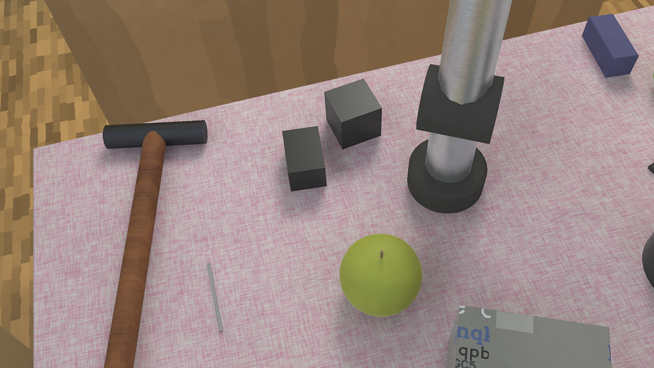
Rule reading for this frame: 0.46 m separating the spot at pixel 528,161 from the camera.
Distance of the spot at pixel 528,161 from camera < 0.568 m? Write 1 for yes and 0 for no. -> 1
